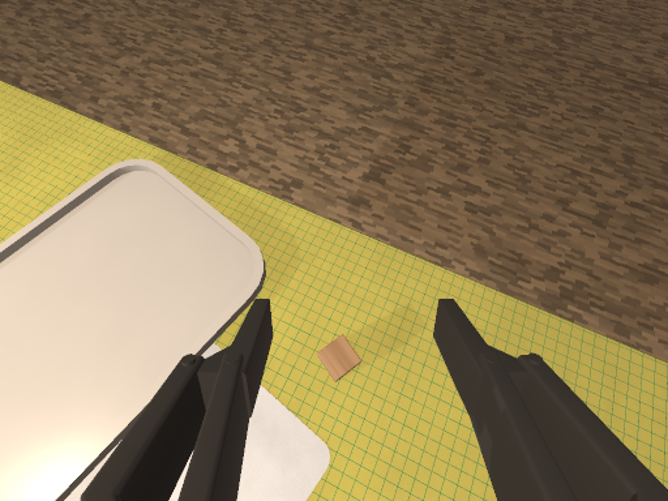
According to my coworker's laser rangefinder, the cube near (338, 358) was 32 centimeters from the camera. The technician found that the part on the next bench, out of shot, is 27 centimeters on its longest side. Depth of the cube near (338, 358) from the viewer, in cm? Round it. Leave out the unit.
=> 32
